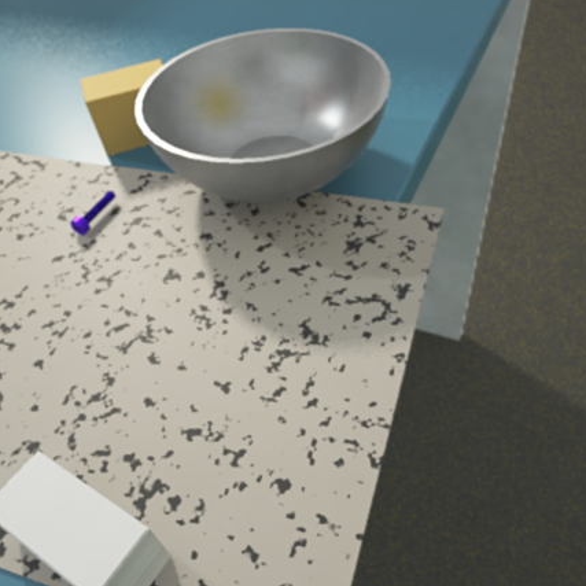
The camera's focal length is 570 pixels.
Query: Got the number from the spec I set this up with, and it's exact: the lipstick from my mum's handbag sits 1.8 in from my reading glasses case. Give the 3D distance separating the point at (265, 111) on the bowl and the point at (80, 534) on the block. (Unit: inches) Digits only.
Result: 12.3
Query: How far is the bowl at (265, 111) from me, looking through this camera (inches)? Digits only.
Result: 16.5
